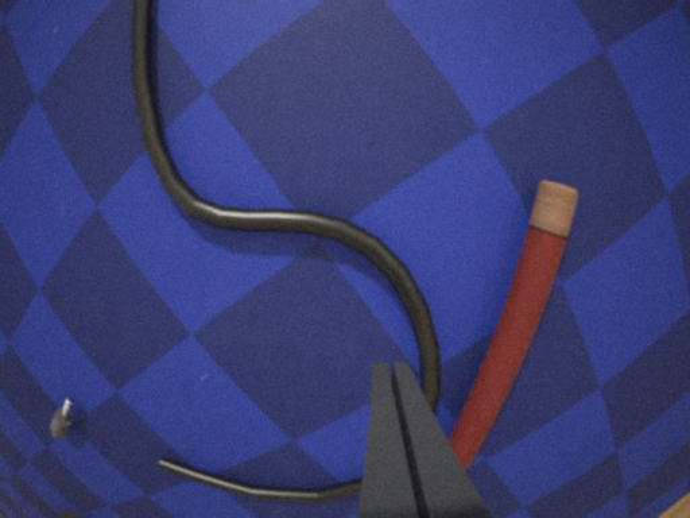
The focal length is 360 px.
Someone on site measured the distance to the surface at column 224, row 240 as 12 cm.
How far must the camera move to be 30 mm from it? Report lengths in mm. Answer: 90 mm
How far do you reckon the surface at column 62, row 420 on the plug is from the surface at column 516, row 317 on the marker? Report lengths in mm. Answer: Around 237 mm
